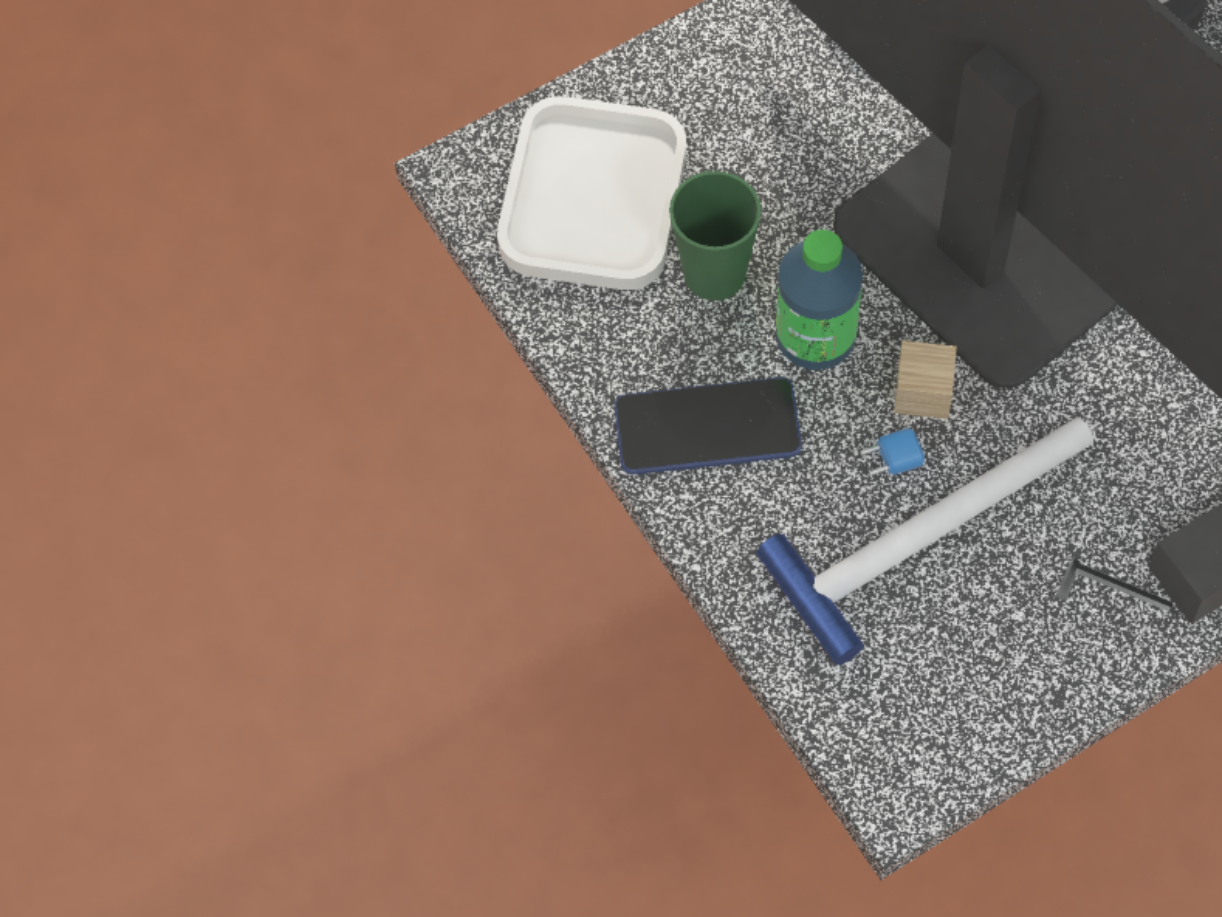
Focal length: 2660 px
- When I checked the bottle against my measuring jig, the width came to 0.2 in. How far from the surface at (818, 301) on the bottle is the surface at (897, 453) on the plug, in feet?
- 0.5 ft
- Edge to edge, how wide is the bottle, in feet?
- Roughly 0.2 ft. The 0.2 in figure must have the wrong number or unit.
